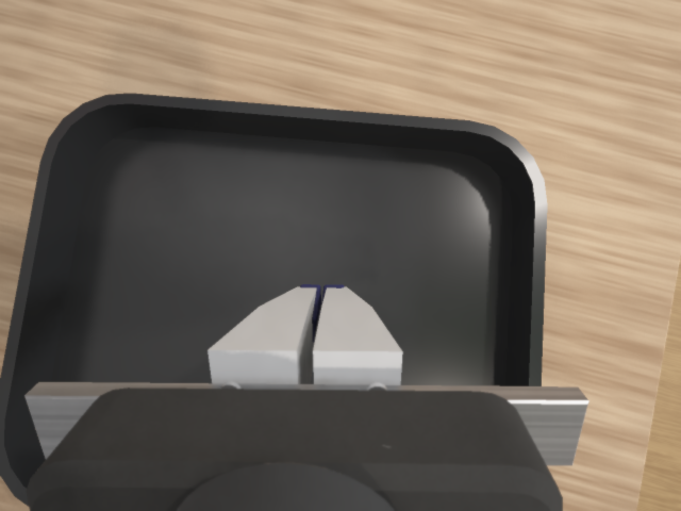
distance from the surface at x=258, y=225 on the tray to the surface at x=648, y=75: 25.6 centimeters.
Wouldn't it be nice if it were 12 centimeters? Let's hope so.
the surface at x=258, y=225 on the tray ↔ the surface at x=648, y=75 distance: 25.6 centimeters.
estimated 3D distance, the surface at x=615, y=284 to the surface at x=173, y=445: 25.4 centimeters.
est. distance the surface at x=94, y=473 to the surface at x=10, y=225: 24.4 centimeters.
